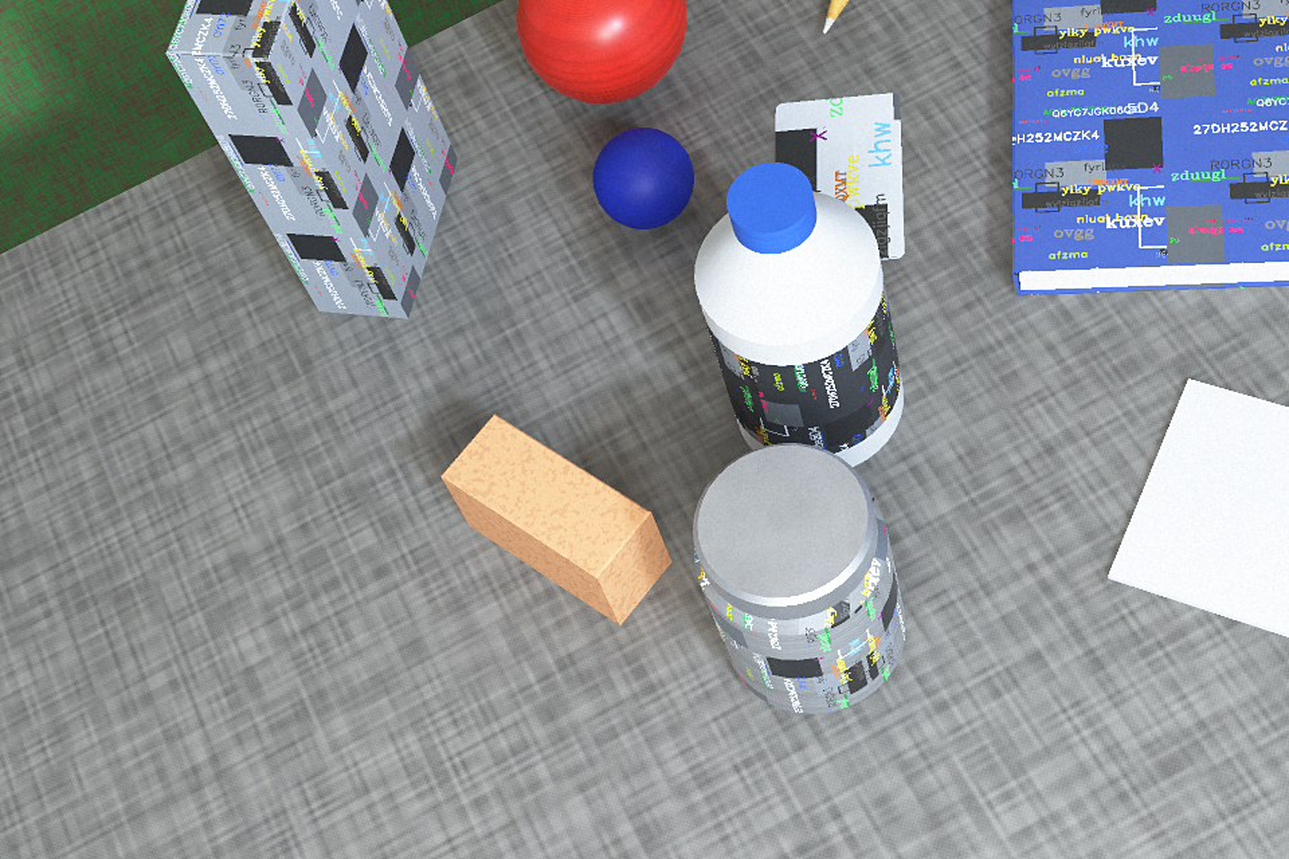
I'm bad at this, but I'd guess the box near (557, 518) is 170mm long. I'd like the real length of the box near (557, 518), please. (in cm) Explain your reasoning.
Distance ~ 82.4 cm
Edges: (460, 453), (654, 581)
Apparent span = sqrt((654 - 460)**2 + (581 - 453)**2) = 232 px
Focal length ~ 2140 px
Real span = distance * apparent span / focal length = 82.4 * 232 / 2140 = 8.9 cm
